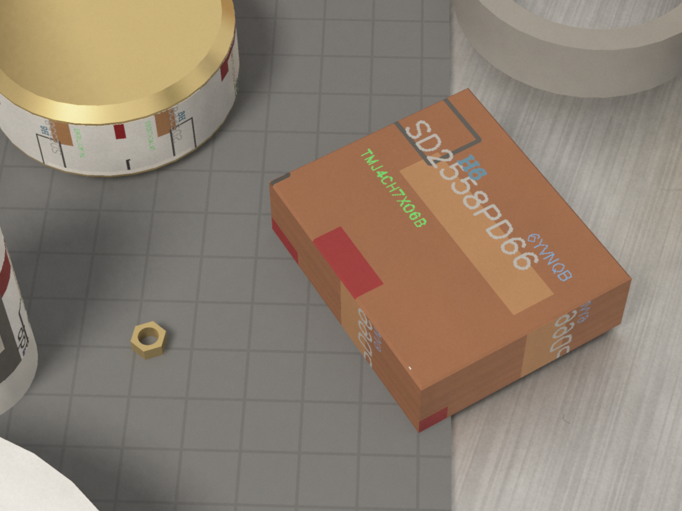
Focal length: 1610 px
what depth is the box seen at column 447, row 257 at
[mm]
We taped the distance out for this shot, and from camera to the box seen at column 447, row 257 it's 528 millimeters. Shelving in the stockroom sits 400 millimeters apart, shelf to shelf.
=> 528 millimeters
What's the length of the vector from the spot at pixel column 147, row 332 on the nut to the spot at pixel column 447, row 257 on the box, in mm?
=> About 104 millimeters
